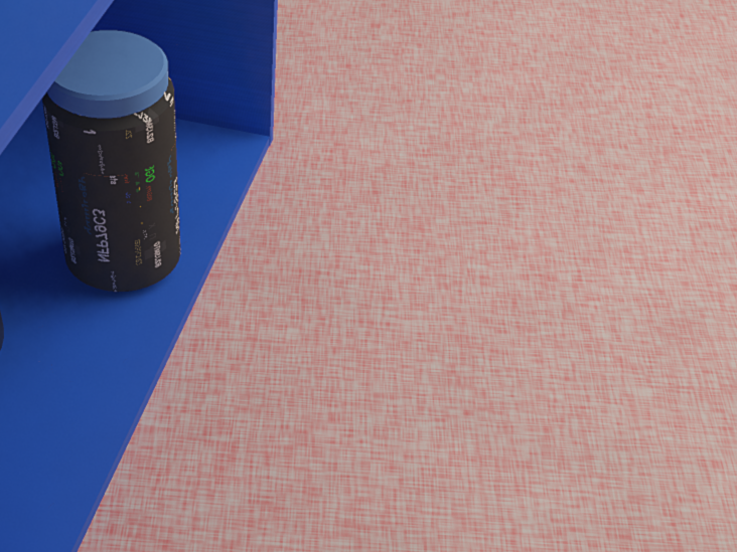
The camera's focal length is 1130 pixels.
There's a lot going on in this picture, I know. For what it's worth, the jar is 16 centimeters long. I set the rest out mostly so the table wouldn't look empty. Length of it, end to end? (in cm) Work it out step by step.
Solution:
Actual size ≈ 16.0 cm (your figure)
There's nothing to calculate: the length is 16.0 cm.
